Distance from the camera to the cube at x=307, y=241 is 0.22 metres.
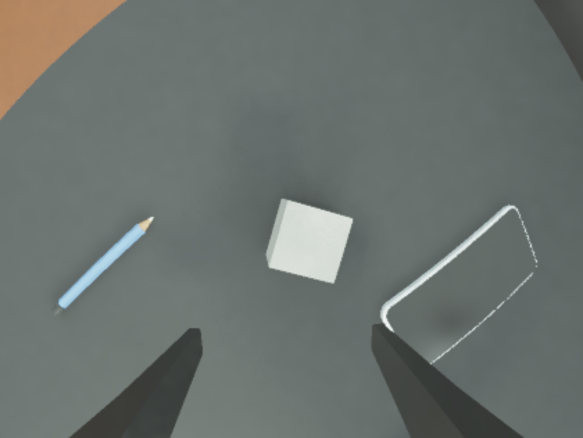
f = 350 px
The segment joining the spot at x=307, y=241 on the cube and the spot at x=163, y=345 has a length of 0.15 metres.
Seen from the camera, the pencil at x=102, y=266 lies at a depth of 0.24 metres.
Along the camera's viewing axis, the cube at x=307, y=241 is 0.22 metres out.
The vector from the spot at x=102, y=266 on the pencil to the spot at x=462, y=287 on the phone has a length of 0.299 metres.
